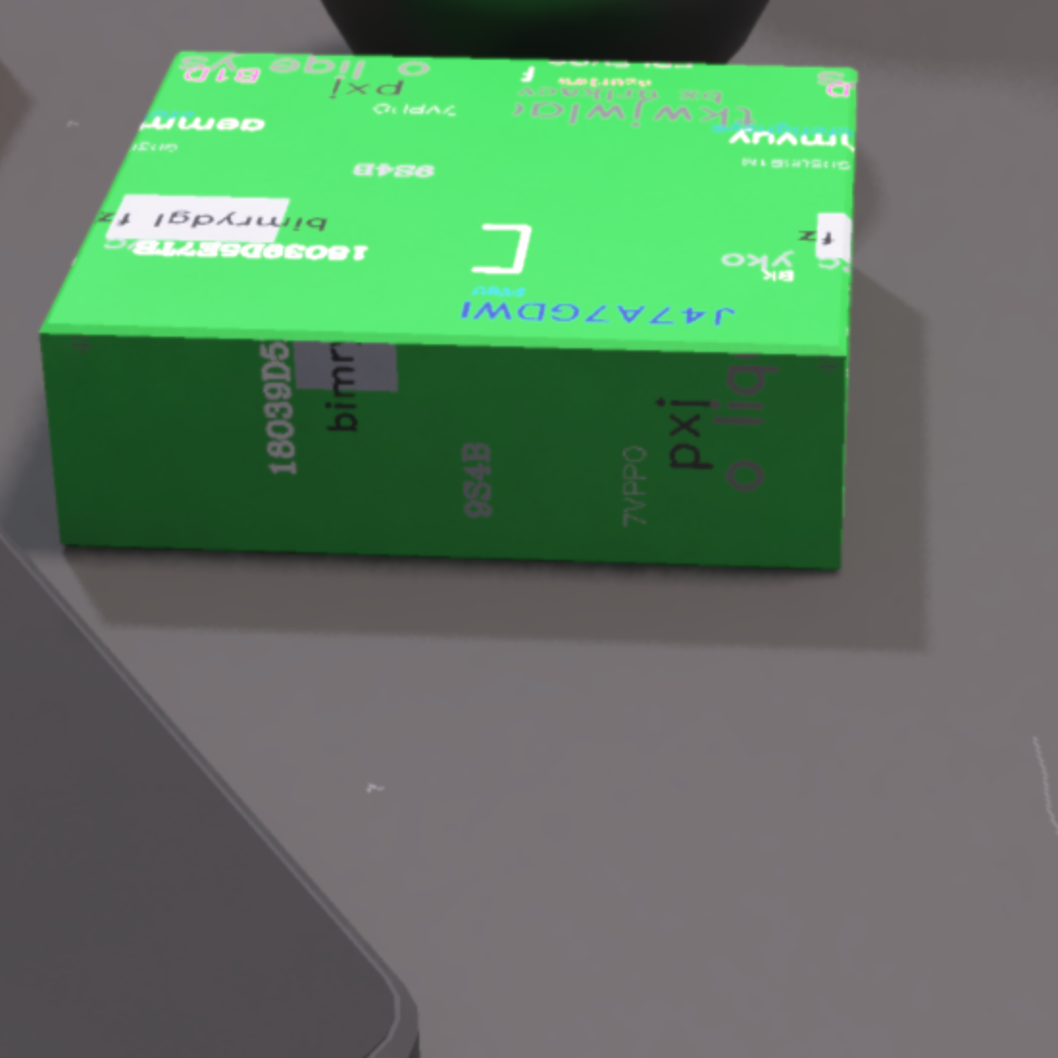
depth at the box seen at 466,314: 0.354 m.
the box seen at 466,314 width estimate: 0.086 m.
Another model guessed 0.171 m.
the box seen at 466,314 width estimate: 0.086 m.
